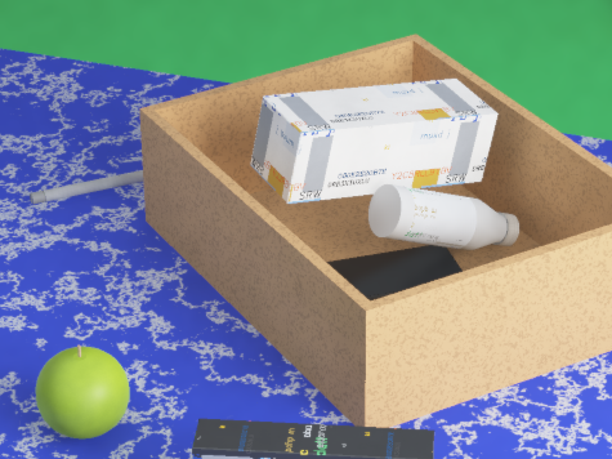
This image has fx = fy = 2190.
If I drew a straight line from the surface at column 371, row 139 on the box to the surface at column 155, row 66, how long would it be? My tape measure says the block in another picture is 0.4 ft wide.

6.5 ft.

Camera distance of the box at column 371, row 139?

6.3 ft.

